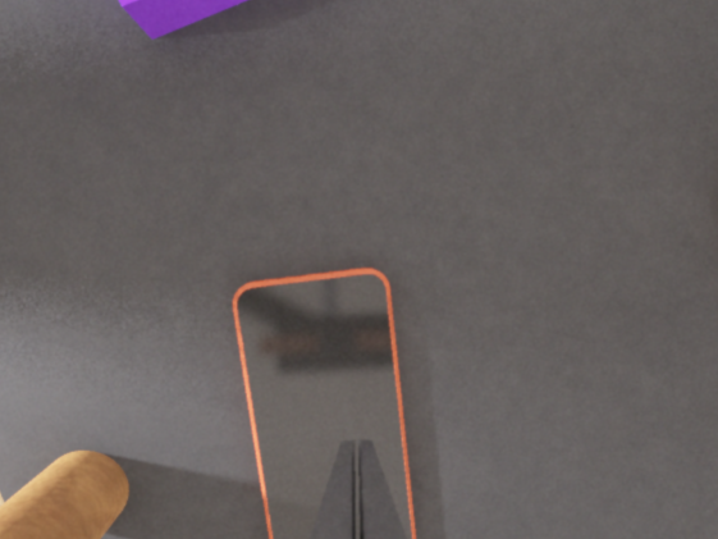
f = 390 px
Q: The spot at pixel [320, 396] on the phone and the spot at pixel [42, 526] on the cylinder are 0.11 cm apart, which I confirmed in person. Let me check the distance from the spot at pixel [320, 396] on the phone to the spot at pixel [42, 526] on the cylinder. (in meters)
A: It looks closer to 0.111 m, so I'd double-check that 0.11 cm.
